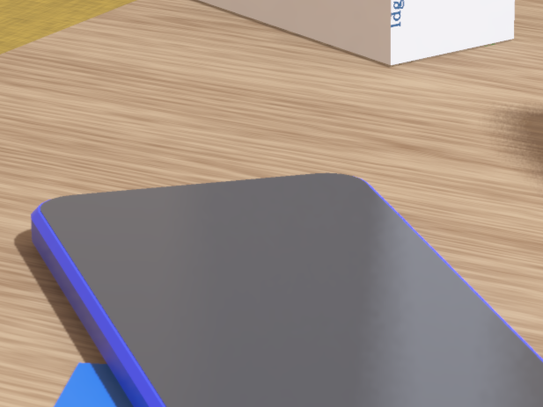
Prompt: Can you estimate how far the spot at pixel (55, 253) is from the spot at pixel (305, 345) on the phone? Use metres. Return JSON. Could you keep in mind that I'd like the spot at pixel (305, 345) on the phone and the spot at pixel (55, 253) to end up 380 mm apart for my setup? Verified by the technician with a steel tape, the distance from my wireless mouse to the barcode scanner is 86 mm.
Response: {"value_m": 0.075}

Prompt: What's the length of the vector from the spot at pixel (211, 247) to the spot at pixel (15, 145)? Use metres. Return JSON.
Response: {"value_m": 0.111}

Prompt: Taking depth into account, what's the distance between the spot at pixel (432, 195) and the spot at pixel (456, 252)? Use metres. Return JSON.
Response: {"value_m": 0.039}

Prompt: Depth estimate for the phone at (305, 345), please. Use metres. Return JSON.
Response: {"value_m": 0.554}

